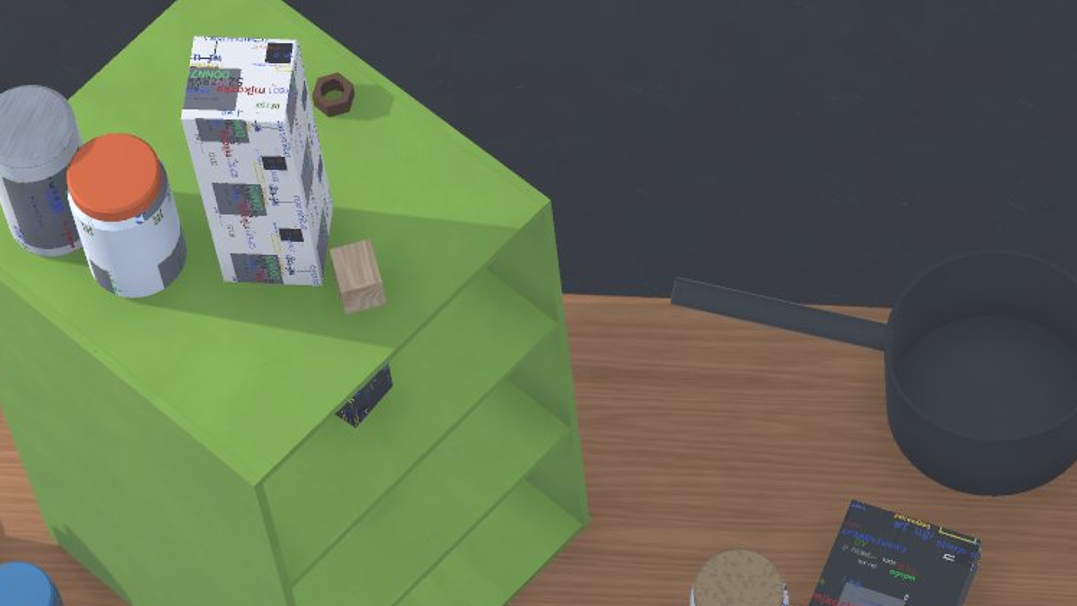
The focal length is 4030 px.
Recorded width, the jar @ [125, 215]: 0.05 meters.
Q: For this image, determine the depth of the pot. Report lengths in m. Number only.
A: 2.38
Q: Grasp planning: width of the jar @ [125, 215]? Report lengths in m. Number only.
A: 0.05
